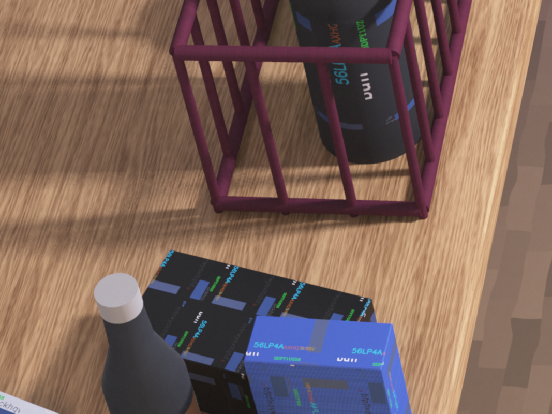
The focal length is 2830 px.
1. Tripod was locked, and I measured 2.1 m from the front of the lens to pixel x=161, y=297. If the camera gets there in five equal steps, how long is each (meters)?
That would be 0.42 m.
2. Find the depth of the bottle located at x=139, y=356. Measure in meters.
That's 1.91 m.
